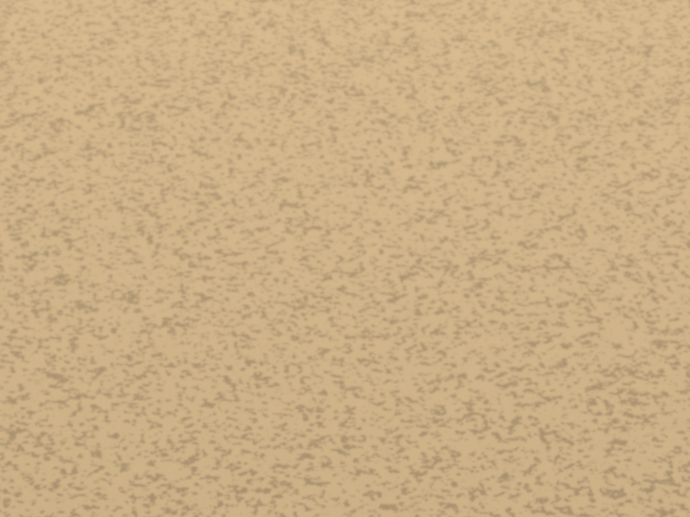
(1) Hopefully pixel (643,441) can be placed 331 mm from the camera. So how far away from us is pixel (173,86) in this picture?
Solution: Around 483 mm
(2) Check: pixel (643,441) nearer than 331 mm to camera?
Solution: No
